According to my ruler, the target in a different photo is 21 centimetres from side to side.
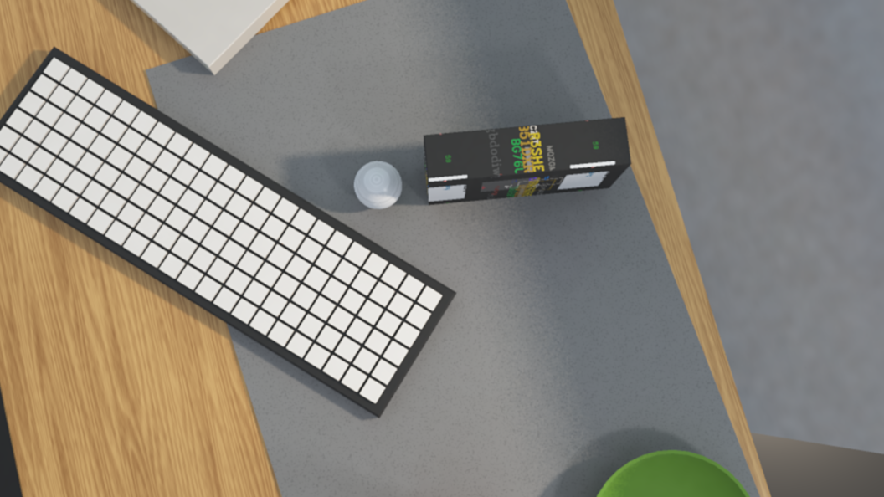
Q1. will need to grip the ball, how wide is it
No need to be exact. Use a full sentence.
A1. Measured across, the ball comes to 4 centimetres.

